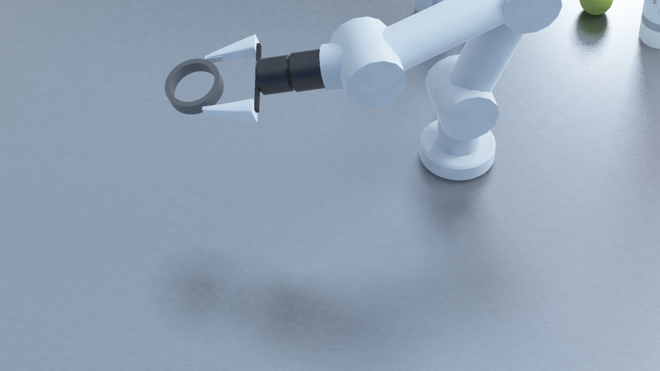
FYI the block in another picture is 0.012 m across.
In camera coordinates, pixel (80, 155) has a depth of 3.9 m.
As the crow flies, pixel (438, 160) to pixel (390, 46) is 0.4 m.
